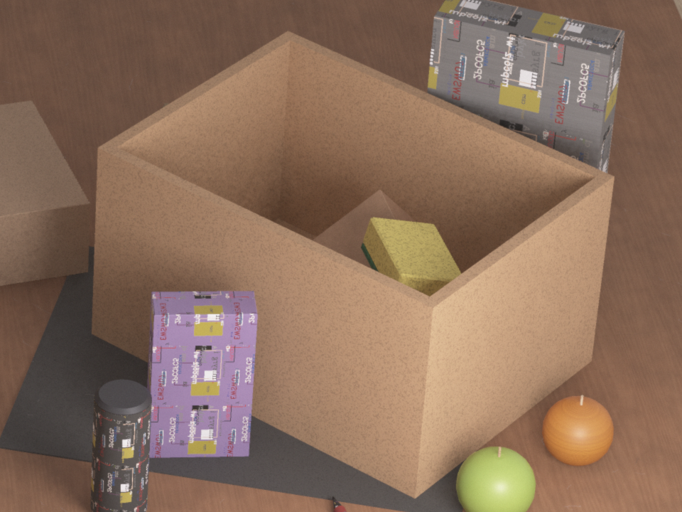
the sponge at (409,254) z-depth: 360 cm
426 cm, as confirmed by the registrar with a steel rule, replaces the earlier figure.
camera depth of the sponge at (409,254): 426 cm
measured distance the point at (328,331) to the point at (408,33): 96 cm
